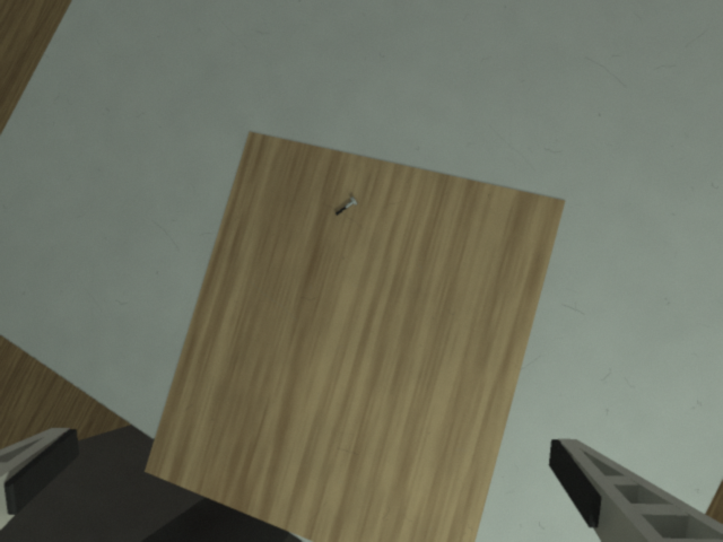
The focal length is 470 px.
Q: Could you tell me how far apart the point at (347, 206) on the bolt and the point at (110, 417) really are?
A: 117.1 cm
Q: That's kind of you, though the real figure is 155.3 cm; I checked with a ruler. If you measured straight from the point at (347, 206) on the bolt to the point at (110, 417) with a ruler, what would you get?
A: 155.3 cm
